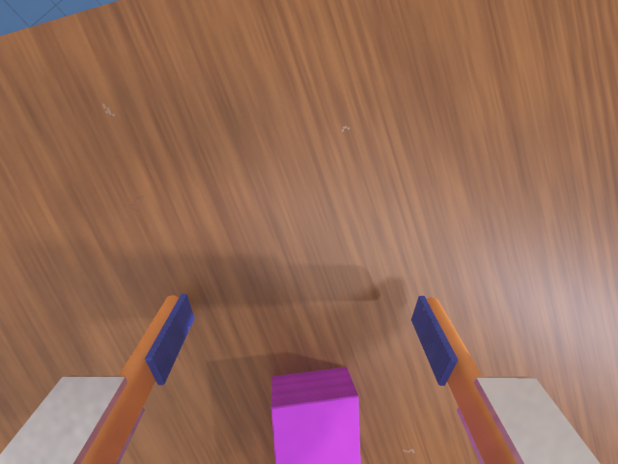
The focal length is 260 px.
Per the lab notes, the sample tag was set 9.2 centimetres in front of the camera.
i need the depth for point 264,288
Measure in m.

0.1 metres

